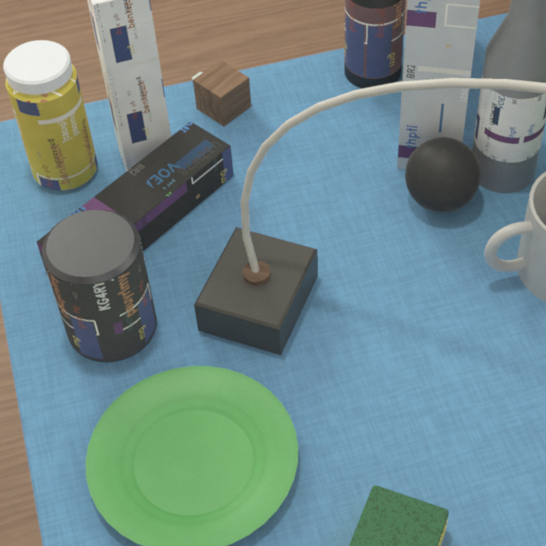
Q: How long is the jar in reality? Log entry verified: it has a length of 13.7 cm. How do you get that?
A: Actual size = 13.7 cm (as stated)
Answer: 13.7 cm
